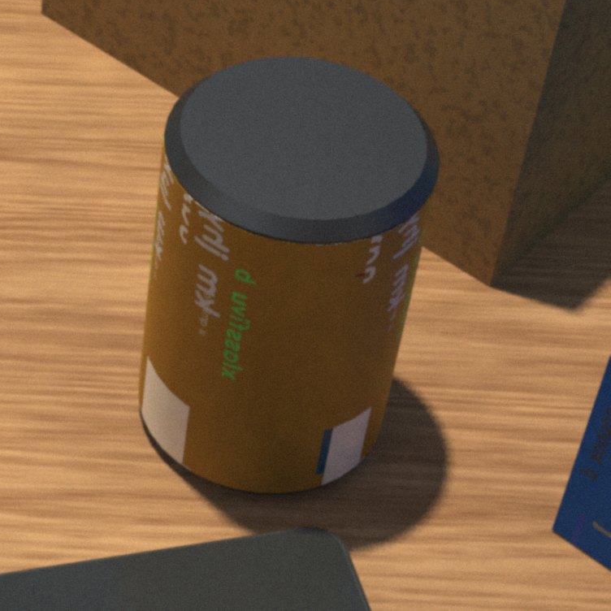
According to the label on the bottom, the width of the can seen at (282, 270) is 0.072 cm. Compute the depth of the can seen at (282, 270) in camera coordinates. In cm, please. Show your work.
0.072 cm can't be right, so I'll go by the picture.
Actual size ≈ 7.2 cm
Edges: (152, 246), (408, 304)
Size in the image = √((408 - 152)² + (304 - 246)²) = 262 px
Focal length ≈ 2040 px
Depth = focal length · actual size / size in the image = 2040 · 7.2 / 262 = 56.1 cm
